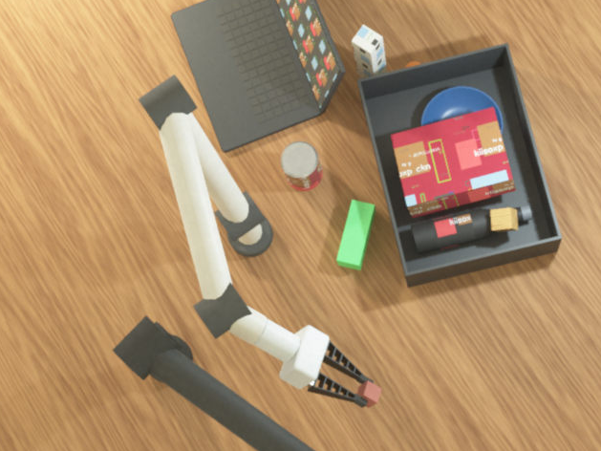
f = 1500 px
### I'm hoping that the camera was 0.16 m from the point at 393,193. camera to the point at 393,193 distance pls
2.97 m

